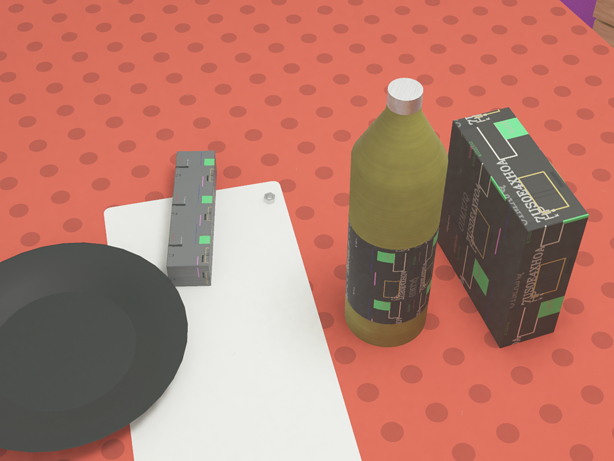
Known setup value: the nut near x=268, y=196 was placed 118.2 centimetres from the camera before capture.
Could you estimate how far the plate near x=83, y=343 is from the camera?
Depth: 103.6 centimetres.
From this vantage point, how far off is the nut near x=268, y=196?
The stated value is 118.2 centimetres.
